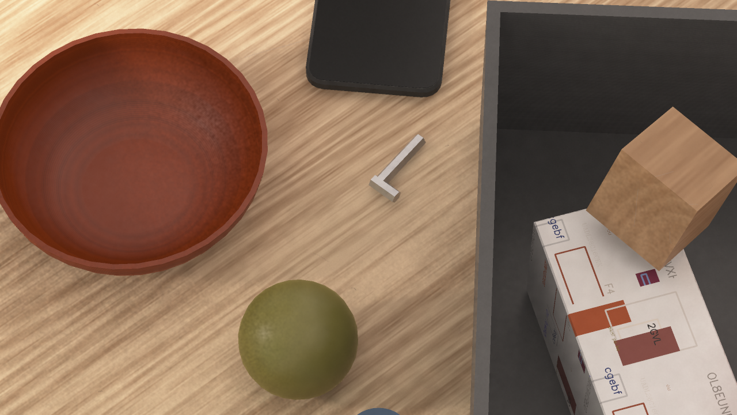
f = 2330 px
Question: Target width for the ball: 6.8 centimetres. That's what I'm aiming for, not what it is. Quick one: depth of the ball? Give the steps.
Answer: True size ≈ 6.2 cm
Edge pixels: (238, 339), (357, 339)
Size in the image = 357 - 238 = 119 px
Distance = focal length * true size / size in the image = 2330 * 6.2 / 119 = 121.4 cm
